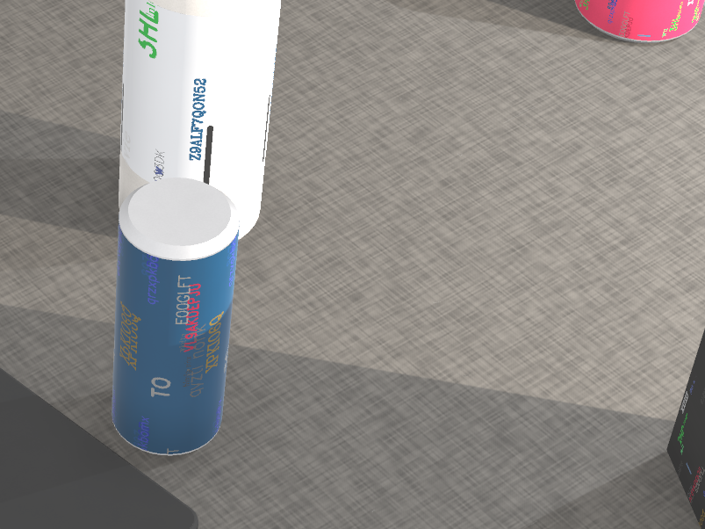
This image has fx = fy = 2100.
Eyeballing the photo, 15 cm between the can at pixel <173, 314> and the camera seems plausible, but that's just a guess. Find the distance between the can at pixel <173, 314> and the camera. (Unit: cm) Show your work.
True size ~ 5.2 cm
Edges: (115, 313), (230, 319)
Size in pixels = sqrt((230 - 115)**2 + (319 - 313)**2) = 115 px
Depth = focal length * true size / size in pixels = 2100 * 5.2 / 115 = 95.0 cm
